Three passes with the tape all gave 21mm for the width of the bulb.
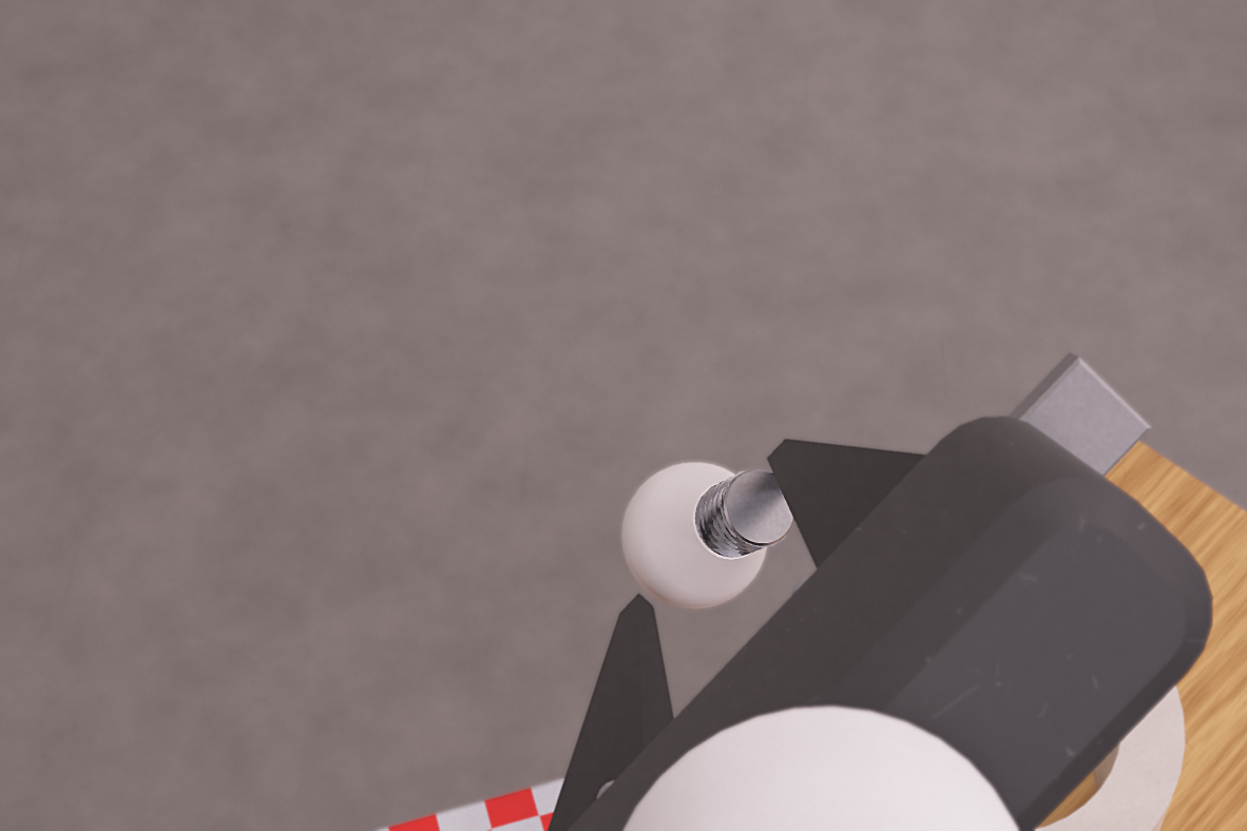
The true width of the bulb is 21mm.
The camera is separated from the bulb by 288mm.
